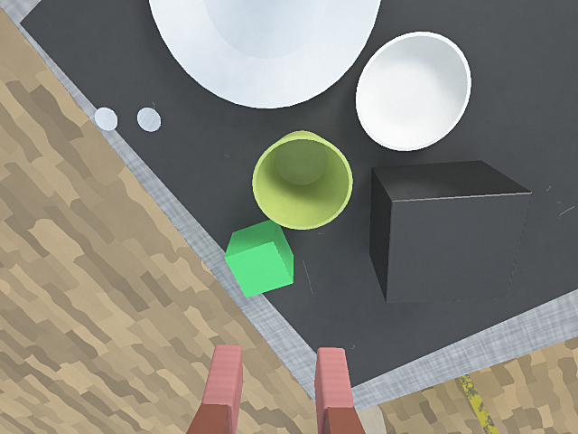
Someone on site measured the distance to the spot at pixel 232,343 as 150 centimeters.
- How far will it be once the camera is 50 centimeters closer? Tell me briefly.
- It works out to 100 centimeters.
